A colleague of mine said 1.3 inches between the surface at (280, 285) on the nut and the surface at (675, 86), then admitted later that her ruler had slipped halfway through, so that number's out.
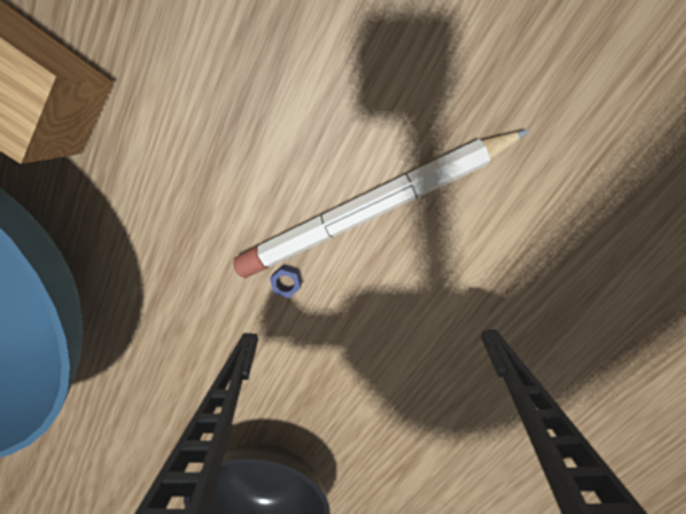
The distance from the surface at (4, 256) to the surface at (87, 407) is 3.8 inches.
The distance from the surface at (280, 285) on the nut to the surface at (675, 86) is 7 inches.
